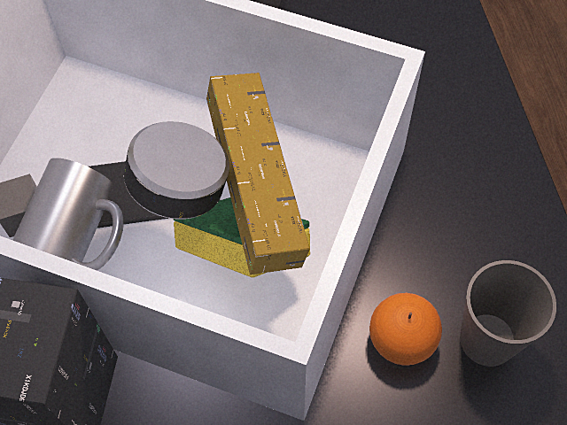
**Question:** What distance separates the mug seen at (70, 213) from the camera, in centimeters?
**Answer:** 79.5 centimetres.

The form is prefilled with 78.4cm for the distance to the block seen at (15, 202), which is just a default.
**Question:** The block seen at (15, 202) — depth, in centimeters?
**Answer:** 84.3 centimetres.

